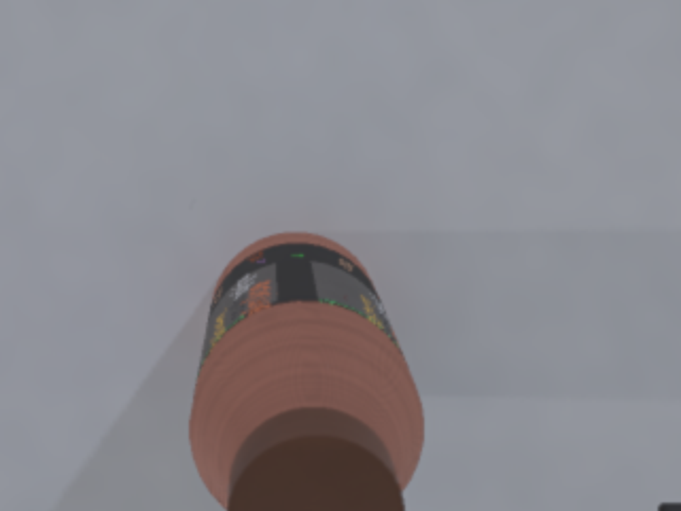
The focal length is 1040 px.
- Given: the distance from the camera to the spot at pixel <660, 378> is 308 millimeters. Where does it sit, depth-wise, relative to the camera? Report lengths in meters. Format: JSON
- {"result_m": 0.308}
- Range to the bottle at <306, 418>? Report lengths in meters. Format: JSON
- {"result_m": 0.178}
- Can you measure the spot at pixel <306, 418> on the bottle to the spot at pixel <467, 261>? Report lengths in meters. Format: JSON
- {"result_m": 0.128}
